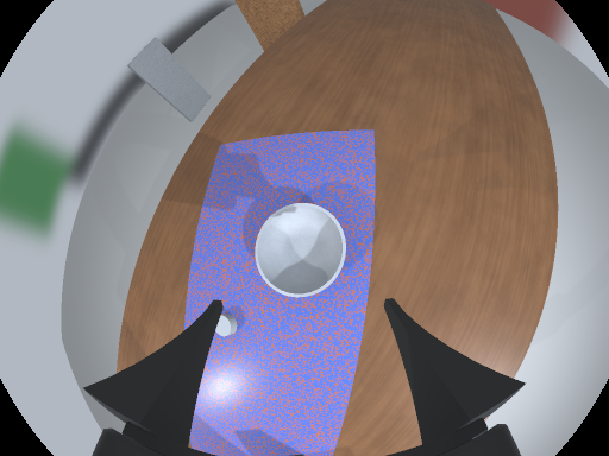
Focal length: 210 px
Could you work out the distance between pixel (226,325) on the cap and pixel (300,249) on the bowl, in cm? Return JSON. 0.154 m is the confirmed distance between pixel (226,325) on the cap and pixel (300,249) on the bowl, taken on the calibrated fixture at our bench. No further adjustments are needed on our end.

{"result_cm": 15.4}

